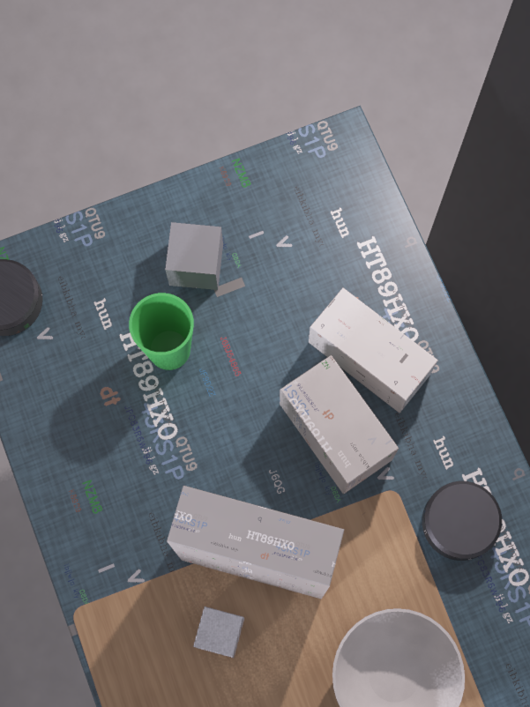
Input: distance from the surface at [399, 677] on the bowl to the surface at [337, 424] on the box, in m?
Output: 0.28 m
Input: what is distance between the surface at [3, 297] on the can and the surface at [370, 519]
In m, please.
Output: 0.49 m
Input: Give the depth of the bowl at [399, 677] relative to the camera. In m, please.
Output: 1.31 m
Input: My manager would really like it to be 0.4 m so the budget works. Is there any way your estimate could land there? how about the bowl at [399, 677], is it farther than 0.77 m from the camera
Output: Yes
